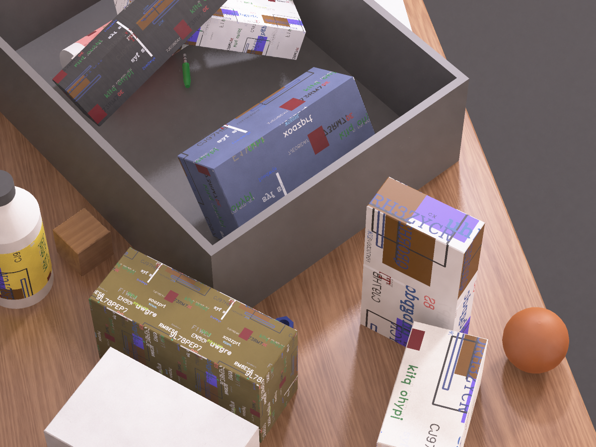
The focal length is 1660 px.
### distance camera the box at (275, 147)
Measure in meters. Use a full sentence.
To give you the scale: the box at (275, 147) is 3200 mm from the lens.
The distance between the lens and the box at (275, 147) is 3.2 m.

